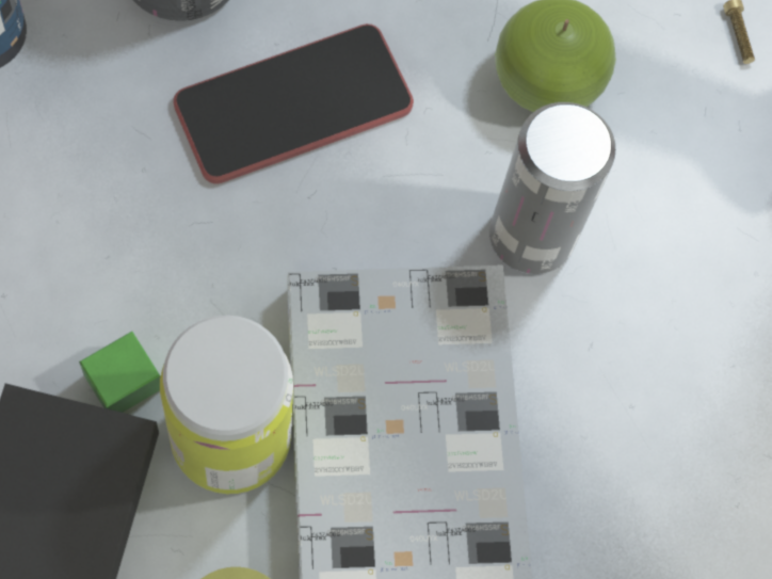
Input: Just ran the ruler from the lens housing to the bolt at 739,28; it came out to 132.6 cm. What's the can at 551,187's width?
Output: The true width of the can at 551,187 is 6.3 cm.
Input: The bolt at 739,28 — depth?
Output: The z-distance from the camera to the bolt at 739,28 is 132.6 cm.
